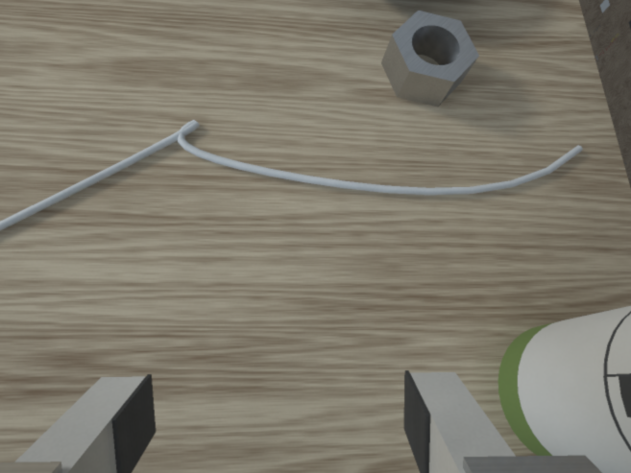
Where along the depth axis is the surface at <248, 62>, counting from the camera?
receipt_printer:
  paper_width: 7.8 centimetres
22.6 centimetres.
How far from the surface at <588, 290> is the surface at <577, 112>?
9.9 centimetres.
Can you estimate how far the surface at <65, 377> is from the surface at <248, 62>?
16.7 centimetres.
